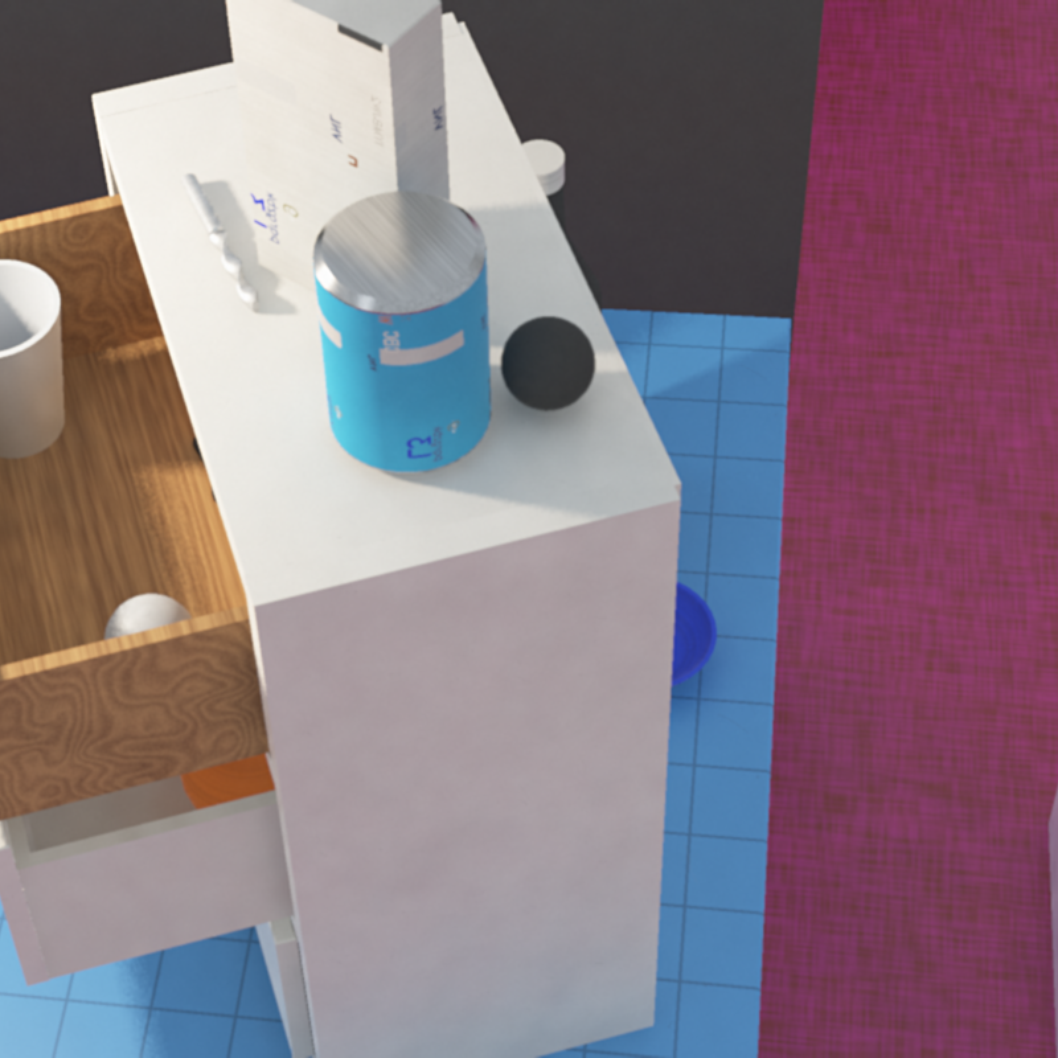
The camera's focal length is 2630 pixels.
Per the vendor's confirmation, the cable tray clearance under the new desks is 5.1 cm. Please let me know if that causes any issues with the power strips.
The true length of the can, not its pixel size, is 12.6 cm.
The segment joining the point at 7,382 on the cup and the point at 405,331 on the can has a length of 31.1 cm.
